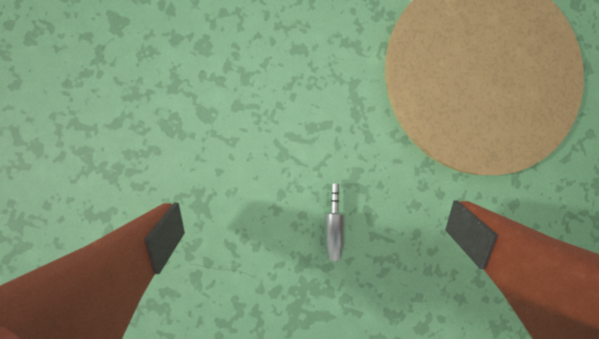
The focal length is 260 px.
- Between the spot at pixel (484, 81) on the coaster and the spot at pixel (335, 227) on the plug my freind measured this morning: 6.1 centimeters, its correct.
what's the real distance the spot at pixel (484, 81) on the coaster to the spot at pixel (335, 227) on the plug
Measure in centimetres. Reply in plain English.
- A straight line from the spot at pixel (484, 81) on the coaster to the spot at pixel (335, 227) on the plug would be 6.1 centimeters long.
